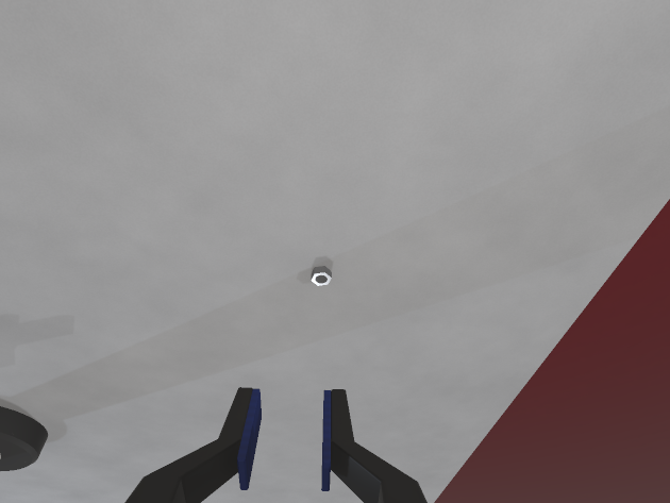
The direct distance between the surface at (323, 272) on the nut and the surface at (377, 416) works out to 0.184 metres.
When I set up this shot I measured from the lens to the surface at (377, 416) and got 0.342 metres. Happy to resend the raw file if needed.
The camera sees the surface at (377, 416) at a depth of 0.342 metres.
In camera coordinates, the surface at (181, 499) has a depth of 0.107 metres.
